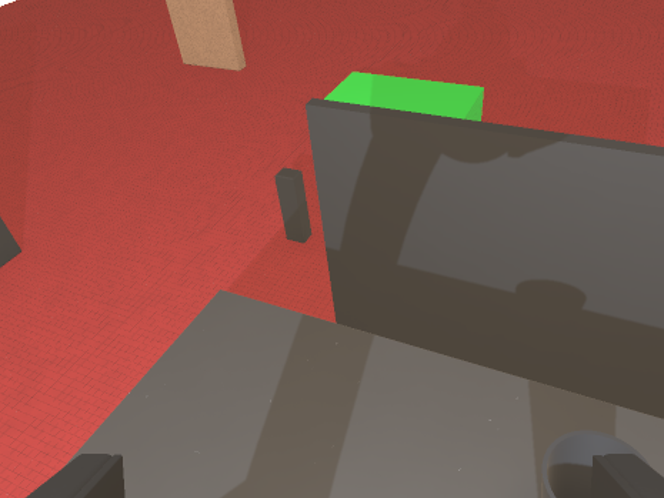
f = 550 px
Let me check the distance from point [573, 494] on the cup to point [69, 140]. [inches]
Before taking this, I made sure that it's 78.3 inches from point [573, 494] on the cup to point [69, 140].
78.3
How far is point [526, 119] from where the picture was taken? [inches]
69
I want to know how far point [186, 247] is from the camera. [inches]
55.5
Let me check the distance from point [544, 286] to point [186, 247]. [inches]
41.4
